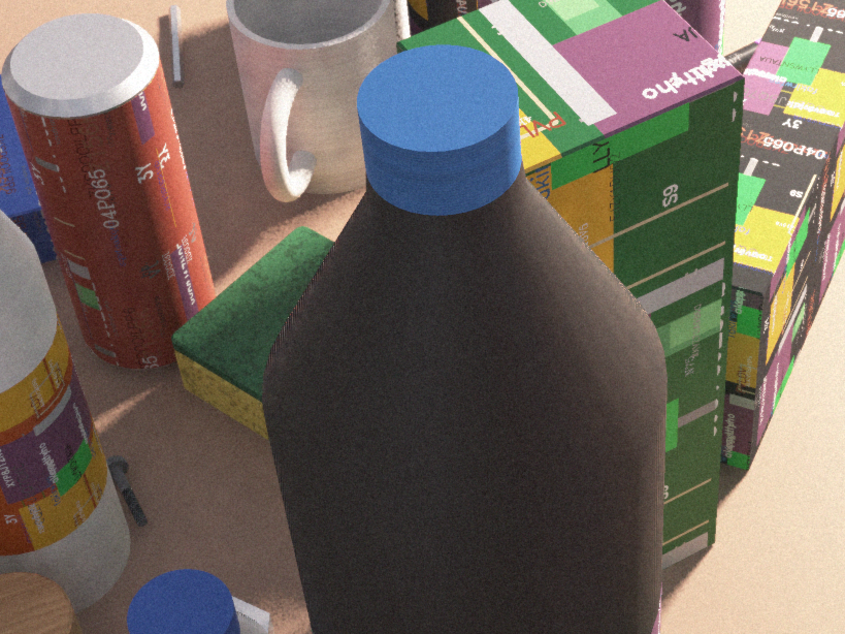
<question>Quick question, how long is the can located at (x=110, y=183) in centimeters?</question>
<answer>13.7 cm</answer>
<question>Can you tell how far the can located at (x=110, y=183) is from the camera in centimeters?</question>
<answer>65.6 cm</answer>
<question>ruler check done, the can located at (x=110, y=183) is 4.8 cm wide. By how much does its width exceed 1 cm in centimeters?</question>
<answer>3.8 cm</answer>
